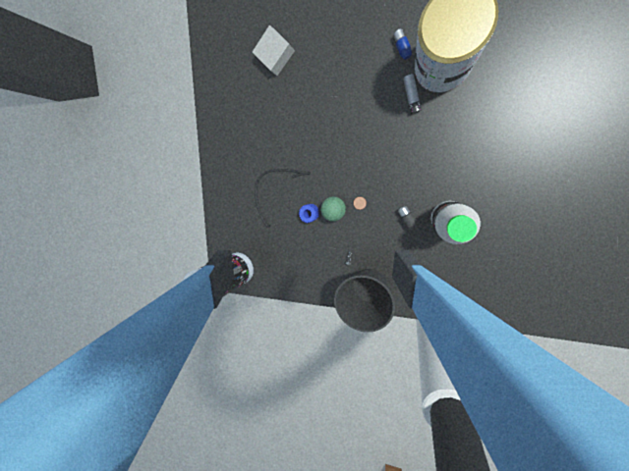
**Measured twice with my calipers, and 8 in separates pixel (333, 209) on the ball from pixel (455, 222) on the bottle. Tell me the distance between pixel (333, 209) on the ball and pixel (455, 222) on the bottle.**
8 in, as you mentioned.

